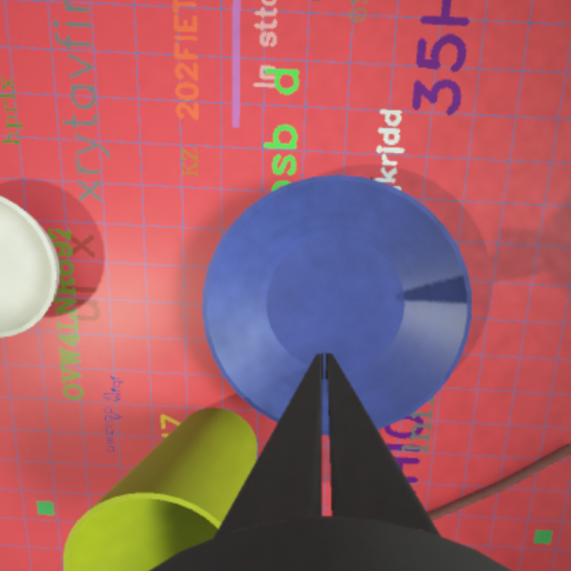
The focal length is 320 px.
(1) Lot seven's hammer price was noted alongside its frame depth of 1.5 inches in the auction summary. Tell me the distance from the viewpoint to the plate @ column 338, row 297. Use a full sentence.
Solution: In camera coordinates, the plate @ column 338, row 297 has a depth of 8.4 inches.
